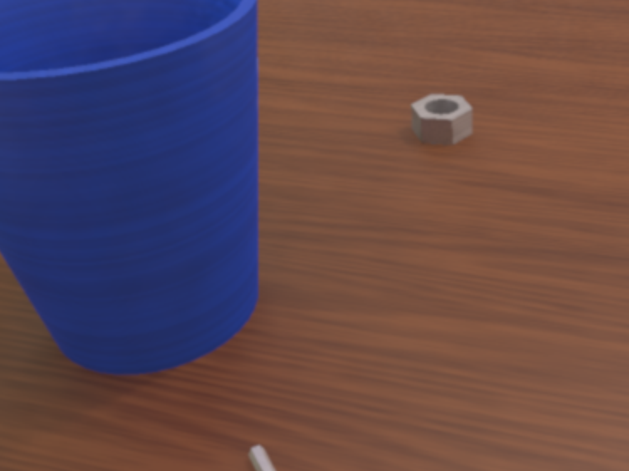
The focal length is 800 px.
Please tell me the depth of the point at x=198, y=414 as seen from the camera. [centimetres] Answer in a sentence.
I'd say 18.6 cm.
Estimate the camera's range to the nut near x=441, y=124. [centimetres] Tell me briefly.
About 27.4 cm.
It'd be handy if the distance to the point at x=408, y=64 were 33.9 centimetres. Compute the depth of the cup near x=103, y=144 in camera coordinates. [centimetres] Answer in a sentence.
I'd say 15.6 cm.
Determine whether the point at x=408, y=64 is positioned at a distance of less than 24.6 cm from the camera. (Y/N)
N
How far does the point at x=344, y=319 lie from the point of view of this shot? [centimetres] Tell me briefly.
About 20.7 cm.
